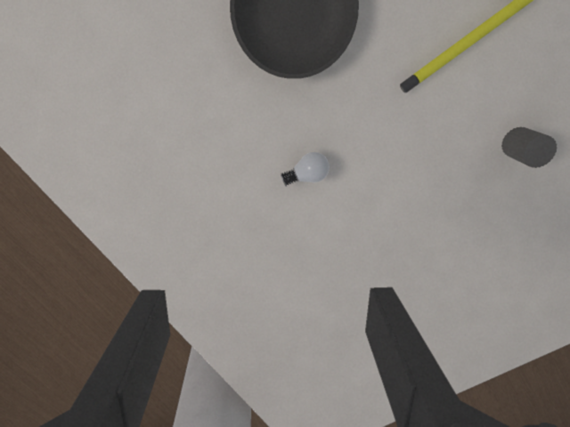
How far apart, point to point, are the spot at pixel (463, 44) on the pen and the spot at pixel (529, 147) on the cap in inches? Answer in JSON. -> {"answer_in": 3.6}
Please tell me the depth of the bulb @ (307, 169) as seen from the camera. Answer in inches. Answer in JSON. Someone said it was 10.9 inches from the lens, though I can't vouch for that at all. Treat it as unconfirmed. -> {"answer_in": 11.7}
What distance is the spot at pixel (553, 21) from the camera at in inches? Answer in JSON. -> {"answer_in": 11.1}
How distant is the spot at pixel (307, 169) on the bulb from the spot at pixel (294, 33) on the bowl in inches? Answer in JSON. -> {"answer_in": 3.8}
